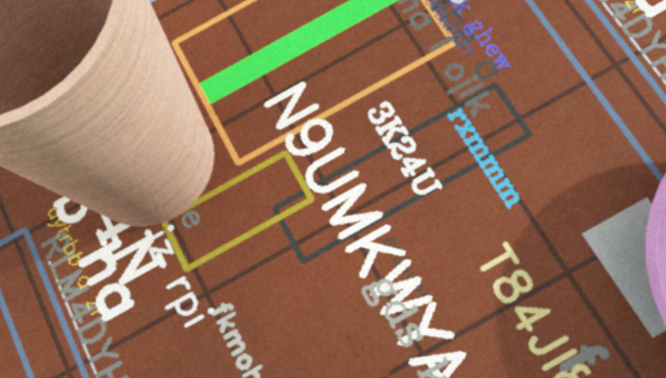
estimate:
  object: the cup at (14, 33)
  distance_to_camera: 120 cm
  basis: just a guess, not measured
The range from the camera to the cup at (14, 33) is 26.9 cm.
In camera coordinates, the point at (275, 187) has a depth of 31 cm.
